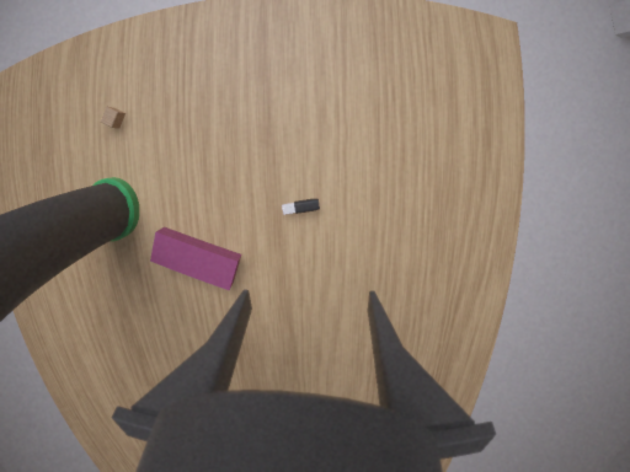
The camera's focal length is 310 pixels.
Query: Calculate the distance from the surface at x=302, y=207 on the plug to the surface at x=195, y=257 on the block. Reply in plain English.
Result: Measured in 3D, the distance from the surface at x=302, y=207 on the plug to the surface at x=195, y=257 on the block is 15 cm.
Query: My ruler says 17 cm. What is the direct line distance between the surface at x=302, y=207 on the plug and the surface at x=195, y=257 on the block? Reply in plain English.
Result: Measured in 3D, the distance from the surface at x=302, y=207 on the plug to the surface at x=195, y=257 on the block is 17 cm.
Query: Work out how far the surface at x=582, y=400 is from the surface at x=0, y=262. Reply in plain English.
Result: Measured in 3D, the distance from the surface at x=582, y=400 to the surface at x=0, y=262 is 346 cm.
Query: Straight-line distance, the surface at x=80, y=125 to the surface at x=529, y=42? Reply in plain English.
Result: In the real scene, the surface at x=80, y=125 and the surface at x=529, y=42 are separated by 179 cm, point to point.
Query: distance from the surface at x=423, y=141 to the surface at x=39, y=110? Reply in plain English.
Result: A straight line from the surface at x=423, y=141 to the surface at x=39, y=110 would be 67 cm long.
